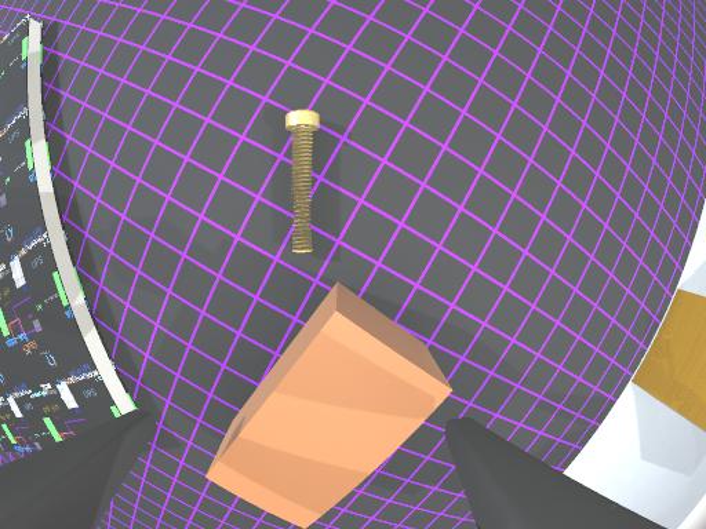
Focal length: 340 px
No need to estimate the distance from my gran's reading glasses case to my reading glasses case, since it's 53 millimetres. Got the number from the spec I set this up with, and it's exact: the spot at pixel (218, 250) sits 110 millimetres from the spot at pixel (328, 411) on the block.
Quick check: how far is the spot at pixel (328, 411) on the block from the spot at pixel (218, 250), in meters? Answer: 0.11 meters
